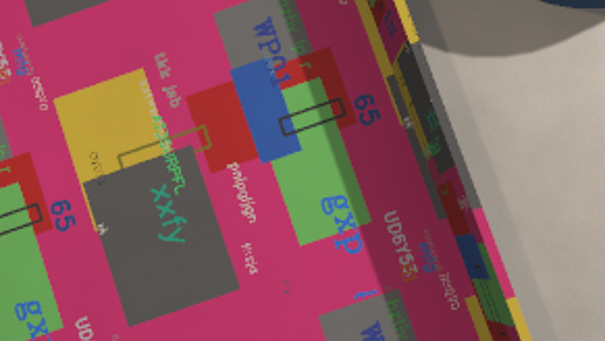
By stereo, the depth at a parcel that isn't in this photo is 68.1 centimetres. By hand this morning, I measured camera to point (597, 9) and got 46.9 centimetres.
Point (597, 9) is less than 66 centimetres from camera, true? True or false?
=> true
